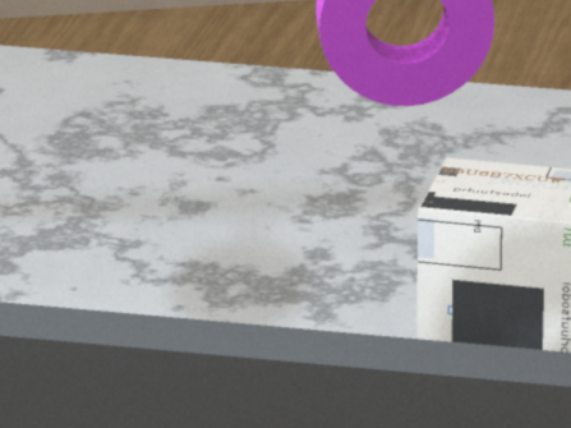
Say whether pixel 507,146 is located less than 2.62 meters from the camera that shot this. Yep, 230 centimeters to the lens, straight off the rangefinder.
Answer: yes
